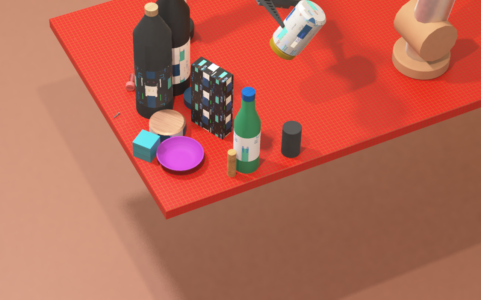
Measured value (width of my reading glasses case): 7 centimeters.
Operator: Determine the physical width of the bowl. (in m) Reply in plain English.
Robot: In reality, the bowl is 0.11 meters wide.
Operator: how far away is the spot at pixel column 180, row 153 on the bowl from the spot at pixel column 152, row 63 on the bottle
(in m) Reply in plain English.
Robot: A string stretched from the spot at pixel column 152, row 63 on the bottle to the spot at pixel column 180, row 153 on the bowl would measure 0.22 meters.
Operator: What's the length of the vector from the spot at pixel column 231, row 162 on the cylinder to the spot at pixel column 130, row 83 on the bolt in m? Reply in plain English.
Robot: The 3D distance between the spot at pixel column 231, row 162 on the cylinder and the spot at pixel column 130, row 83 on the bolt comes to 0.37 meters.
